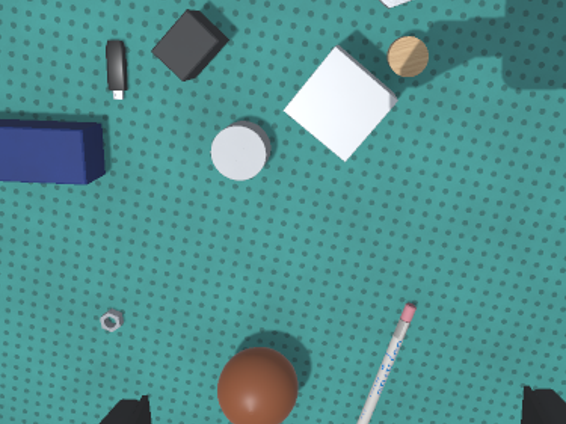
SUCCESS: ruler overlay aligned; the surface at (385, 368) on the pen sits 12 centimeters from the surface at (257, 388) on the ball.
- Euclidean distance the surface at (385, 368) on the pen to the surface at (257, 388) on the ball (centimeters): 12
